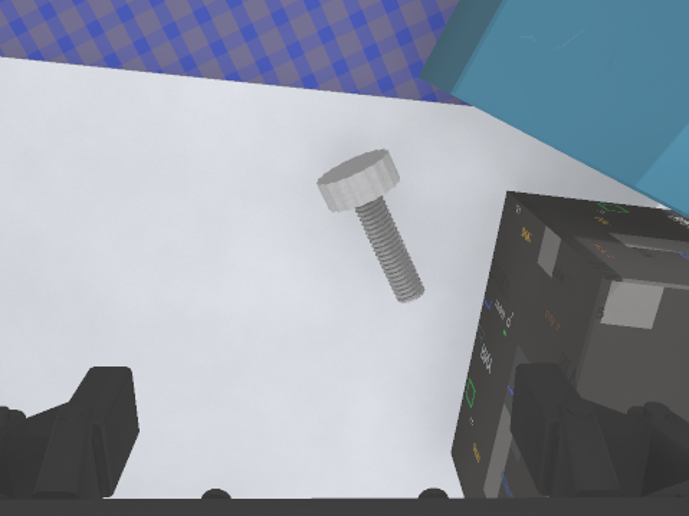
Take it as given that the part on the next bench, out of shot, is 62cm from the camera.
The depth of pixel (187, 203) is 25cm.
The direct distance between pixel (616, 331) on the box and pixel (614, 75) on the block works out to 7cm.
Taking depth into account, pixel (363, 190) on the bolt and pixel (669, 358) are 10cm apart.
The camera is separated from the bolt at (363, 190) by 22cm.
